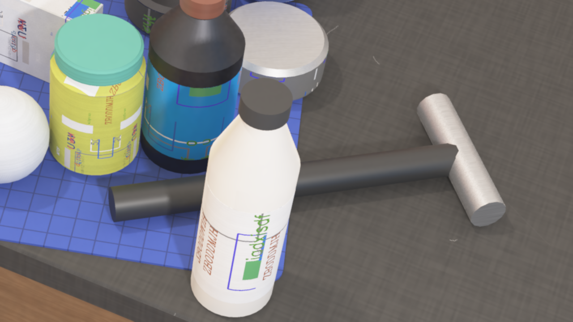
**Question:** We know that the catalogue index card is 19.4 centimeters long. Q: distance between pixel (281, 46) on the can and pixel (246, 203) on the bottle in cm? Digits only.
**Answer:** 24.5

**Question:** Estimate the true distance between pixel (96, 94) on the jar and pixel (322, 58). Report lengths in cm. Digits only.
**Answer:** 20.5

